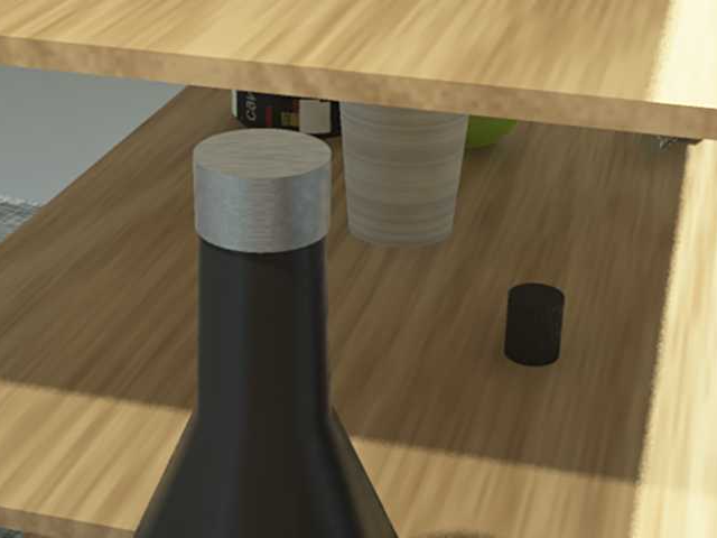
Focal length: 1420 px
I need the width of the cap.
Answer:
2 cm
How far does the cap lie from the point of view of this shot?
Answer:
51.2 cm
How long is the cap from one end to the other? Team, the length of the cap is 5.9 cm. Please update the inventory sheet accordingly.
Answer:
5.9 cm
